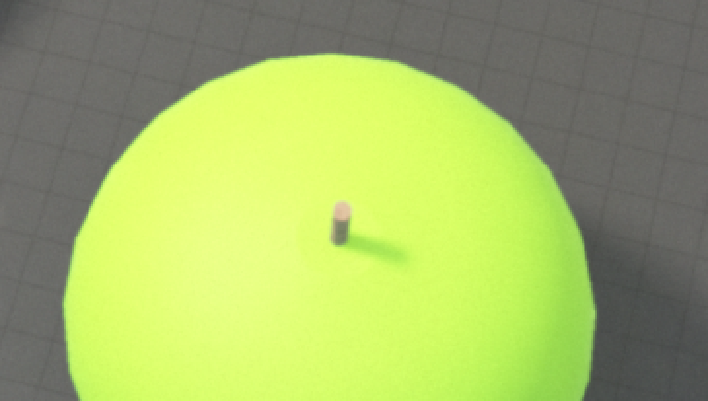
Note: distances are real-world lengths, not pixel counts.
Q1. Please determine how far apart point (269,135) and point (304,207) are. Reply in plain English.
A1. Taking depth into account, point (269,135) and point (304,207) are 0.012 meters apart.

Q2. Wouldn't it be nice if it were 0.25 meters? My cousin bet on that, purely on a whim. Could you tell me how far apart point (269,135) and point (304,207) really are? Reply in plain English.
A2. A string stretched from point (269,135) to point (304,207) would measure 0.012 meters.

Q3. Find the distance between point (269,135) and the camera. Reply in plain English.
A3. Point (269,135) is at a depth of 0.25 meters.

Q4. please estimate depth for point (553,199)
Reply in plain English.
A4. Point (553,199) is at a depth of 0.262 meters.

